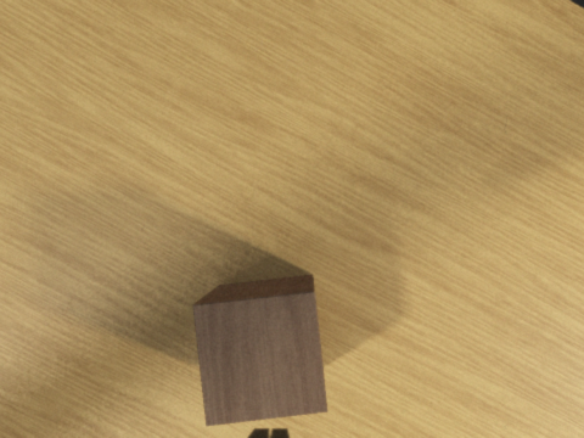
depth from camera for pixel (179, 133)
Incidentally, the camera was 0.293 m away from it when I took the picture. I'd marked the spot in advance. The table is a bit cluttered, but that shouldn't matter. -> 0.293 m.
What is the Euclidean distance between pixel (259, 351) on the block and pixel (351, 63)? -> 0.204 m
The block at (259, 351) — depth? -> That's 0.223 m.
